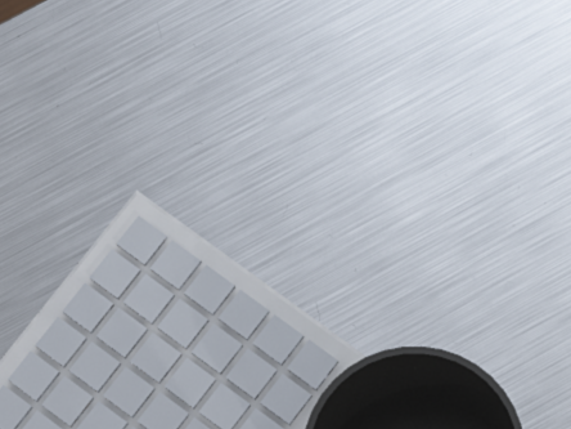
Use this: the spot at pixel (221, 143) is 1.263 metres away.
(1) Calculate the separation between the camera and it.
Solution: No need to estimate: it's 1.263 metres.
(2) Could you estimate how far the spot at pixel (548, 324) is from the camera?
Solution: Depth: 1.226 metres.
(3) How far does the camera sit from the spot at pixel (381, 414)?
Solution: That's 1.217 metres.
